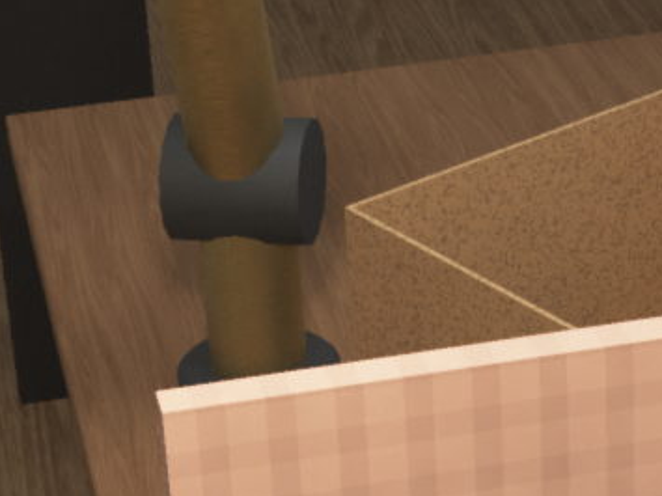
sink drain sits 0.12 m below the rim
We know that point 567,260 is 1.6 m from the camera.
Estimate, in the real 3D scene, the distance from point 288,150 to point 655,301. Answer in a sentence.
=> Going straight from point 288,150 to point 655,301 covers 0.26 m.
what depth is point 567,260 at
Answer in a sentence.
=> Point 567,260 is at a depth of 1.6 m.
